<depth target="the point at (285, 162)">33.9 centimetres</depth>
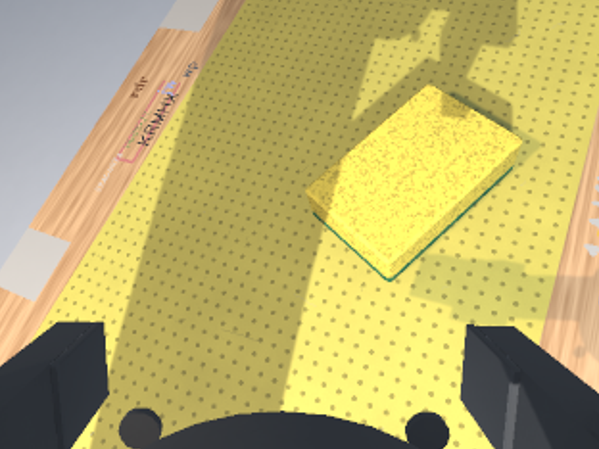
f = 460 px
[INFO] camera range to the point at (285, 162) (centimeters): 33.9
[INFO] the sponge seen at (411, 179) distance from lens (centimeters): 27.6
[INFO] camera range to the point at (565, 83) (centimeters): 32.4
